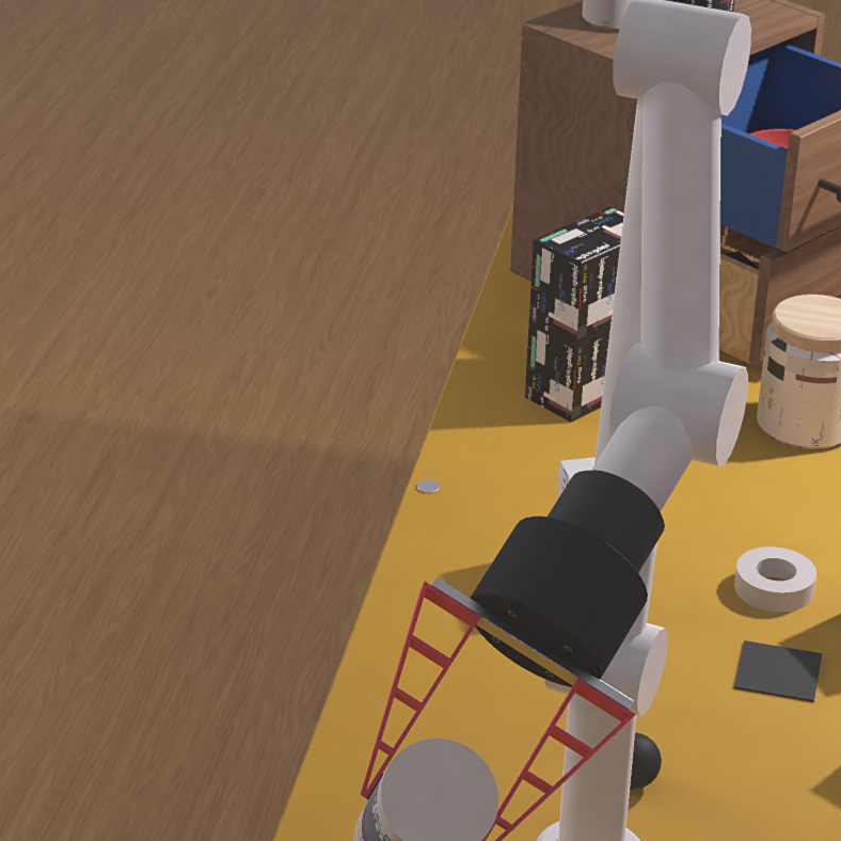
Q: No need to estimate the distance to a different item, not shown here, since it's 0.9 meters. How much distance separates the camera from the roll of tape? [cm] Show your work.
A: Real size ≈ 6.2 cm
Opposite edges: (735, 574), (815, 584)
Apparent size = √((815 - 735)² + (584 - 574)²) = 81 px
Focal length ≈ 2320 px
Depth = focal length · real size / apparent size = 2320 · 6.2 / 81 = 177.6 cm
